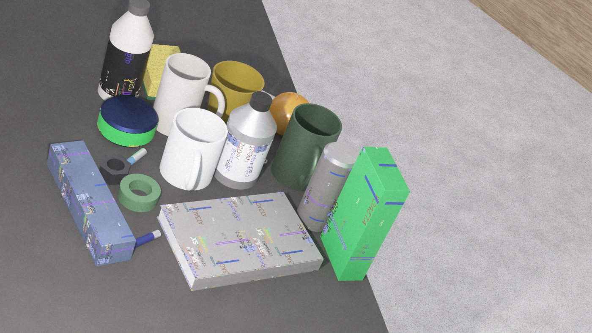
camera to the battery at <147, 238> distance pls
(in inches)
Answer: 47.2 inches, roughly.
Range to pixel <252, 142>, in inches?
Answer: Roughly 50.5 inches from the viewpoint.
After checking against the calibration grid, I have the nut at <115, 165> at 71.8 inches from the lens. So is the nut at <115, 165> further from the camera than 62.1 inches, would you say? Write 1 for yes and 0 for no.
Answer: 1
